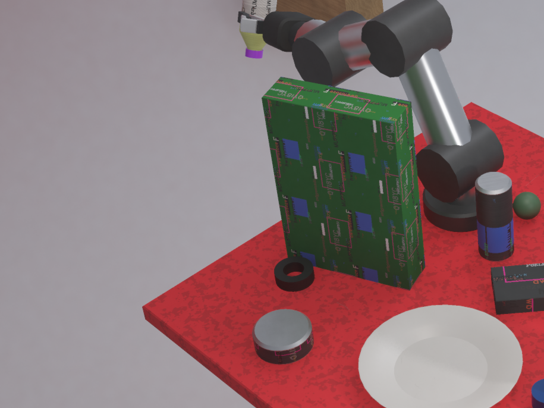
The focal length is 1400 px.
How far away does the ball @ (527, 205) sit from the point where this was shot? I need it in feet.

Approx. 6.9 feet

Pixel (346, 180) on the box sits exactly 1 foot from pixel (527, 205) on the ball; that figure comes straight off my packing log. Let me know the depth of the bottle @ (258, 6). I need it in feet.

Approx. 7.4 feet

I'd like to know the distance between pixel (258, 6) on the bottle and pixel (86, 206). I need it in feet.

Approx. 3.9 feet

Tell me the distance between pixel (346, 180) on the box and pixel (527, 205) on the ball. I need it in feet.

1 foot

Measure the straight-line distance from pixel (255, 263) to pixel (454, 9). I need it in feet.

Approx. 6.3 feet

